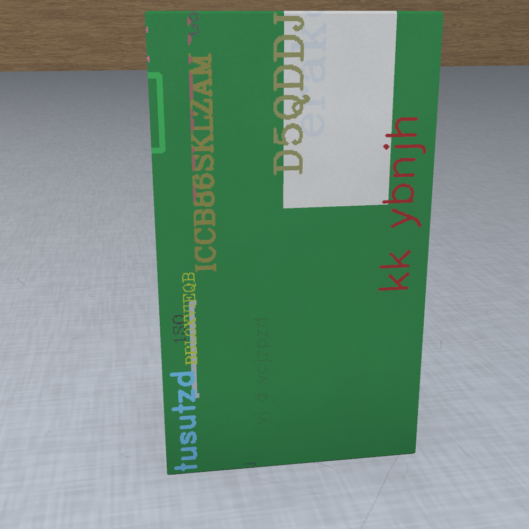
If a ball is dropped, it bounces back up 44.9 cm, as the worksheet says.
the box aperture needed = 9.2 cm
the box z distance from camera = 24.4 cm
